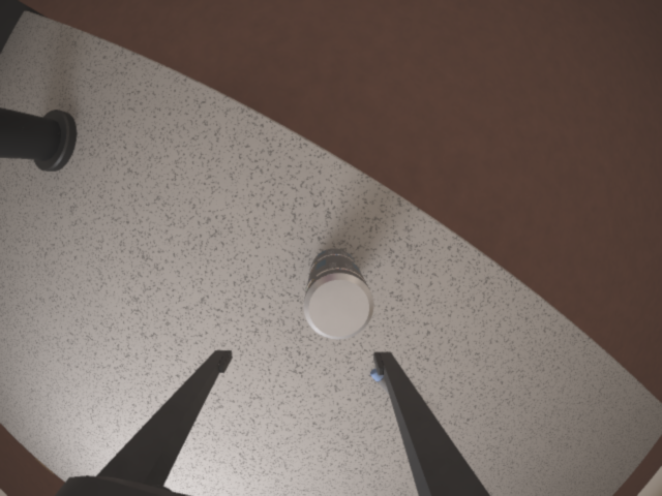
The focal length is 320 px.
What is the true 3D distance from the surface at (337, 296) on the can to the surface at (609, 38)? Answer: 2165 millimetres
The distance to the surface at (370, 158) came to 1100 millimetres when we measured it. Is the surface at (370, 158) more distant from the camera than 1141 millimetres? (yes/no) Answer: no
